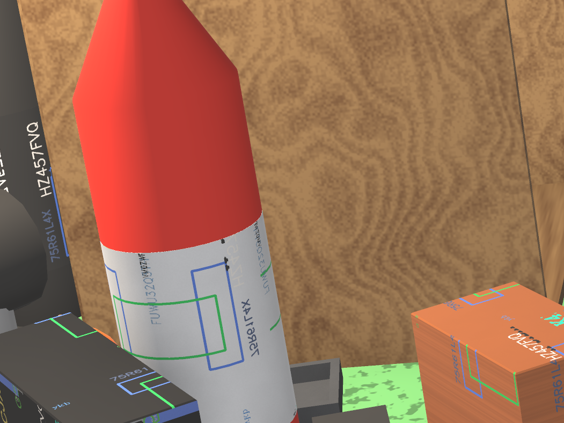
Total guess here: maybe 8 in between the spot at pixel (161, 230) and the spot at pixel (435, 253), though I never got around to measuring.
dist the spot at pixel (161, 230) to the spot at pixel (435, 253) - 9.9 in
